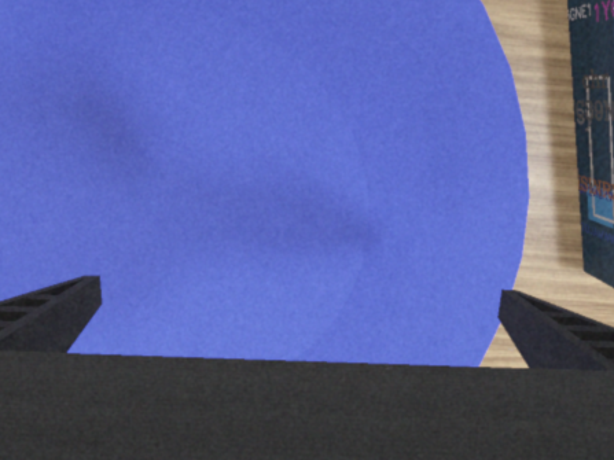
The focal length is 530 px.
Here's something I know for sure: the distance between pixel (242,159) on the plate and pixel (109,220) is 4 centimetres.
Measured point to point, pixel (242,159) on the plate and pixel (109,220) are 4 centimetres apart.
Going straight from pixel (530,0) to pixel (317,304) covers 10.1 centimetres.
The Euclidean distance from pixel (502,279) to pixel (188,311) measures 8.9 centimetres.
